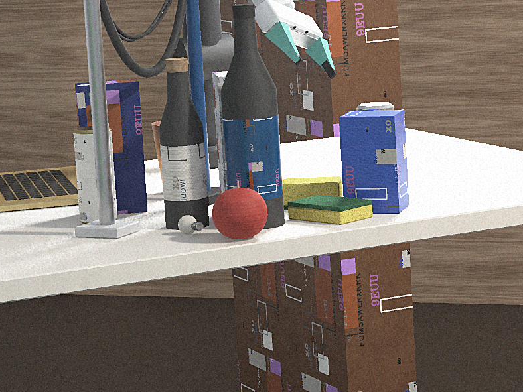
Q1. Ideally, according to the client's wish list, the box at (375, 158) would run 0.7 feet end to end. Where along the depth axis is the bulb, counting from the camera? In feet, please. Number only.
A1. 9.4

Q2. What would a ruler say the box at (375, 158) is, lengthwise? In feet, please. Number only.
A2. 0.5

